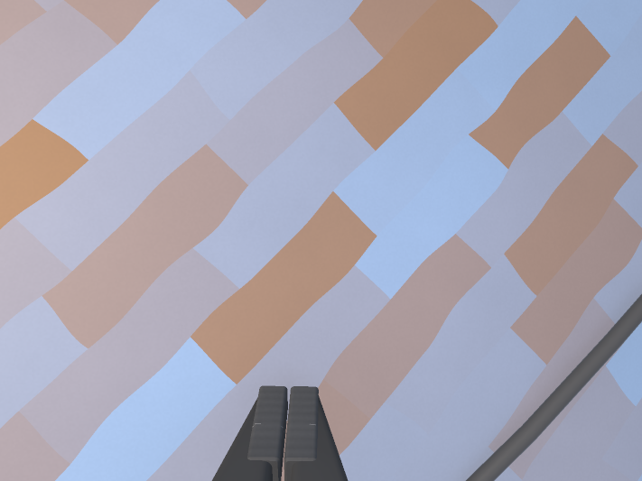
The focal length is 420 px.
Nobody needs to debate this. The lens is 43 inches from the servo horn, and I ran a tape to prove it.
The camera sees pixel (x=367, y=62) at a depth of 5 inches.
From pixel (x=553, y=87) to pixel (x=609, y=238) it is 2 inches.
